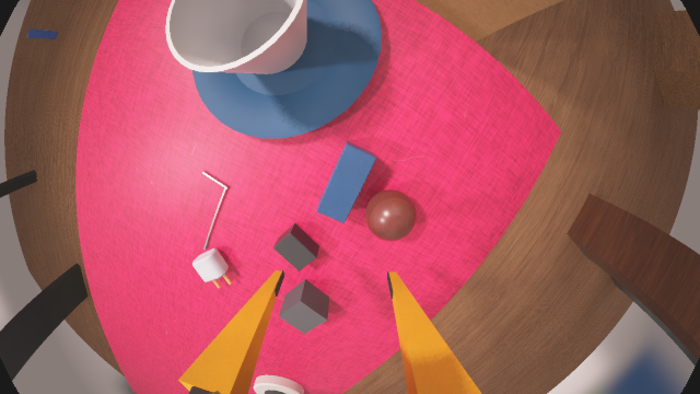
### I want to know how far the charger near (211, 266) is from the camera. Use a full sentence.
The distance between the lens and the charger near (211, 266) is 0.211 meters.

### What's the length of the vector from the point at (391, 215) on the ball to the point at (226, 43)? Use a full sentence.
In the real scene, the point at (391, 215) on the ball and the point at (226, 43) are separated by 0.185 meters, point to point.

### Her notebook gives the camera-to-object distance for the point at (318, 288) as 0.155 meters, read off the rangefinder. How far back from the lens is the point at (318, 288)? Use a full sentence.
Relative to the camera, the point at (318, 288) sits at a depth of 0.155 meters.

